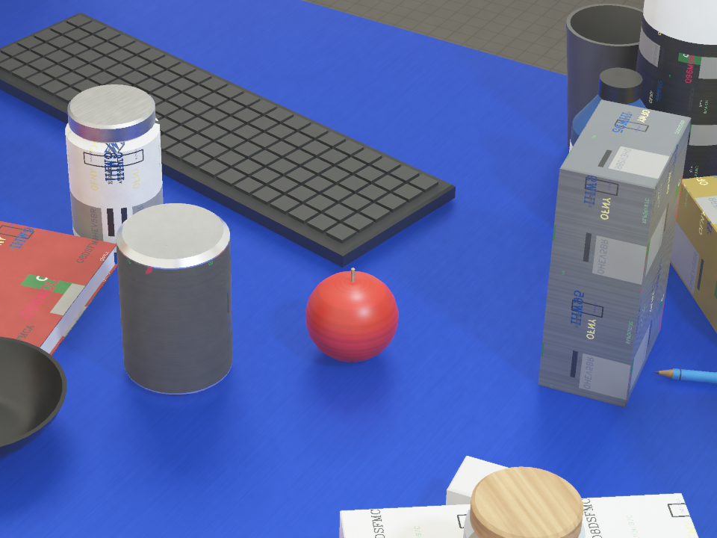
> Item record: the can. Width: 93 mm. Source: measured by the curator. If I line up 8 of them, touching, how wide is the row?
744 mm.
